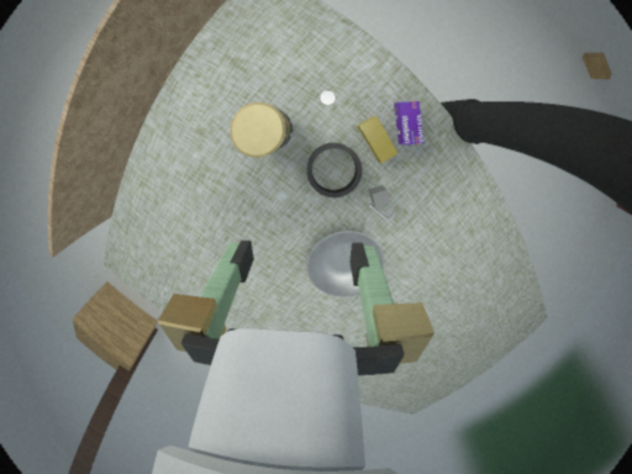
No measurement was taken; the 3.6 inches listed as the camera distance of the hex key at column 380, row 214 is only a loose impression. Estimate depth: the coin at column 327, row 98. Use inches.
13.5

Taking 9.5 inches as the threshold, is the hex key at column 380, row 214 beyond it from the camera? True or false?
True

